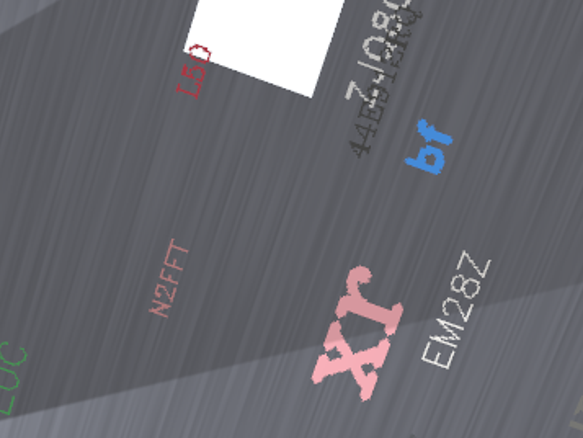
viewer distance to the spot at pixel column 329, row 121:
18.5 cm.
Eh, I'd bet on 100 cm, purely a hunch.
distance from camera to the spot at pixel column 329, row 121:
18.5 cm.
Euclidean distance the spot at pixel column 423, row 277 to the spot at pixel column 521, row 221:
2.7 cm.
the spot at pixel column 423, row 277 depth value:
18.7 cm.
